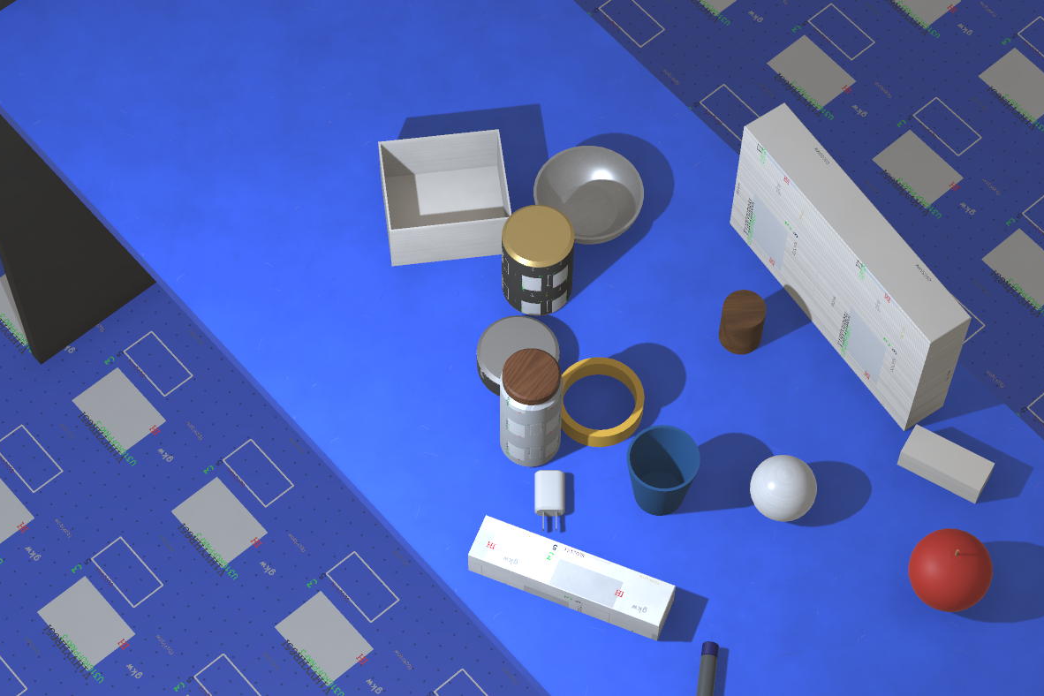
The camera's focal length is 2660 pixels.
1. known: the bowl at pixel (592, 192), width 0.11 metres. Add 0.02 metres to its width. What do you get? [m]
0.13 metres.
